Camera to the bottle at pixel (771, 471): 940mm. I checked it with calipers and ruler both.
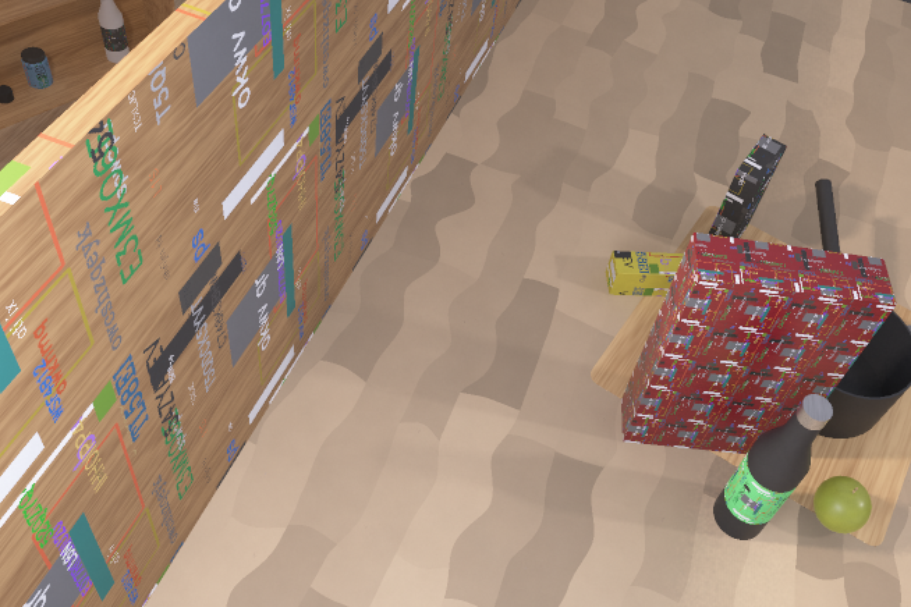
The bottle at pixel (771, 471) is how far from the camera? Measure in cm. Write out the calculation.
Distance = 94.0 cm, as given
No estimate is needed, so the answer is 94.0 cm.
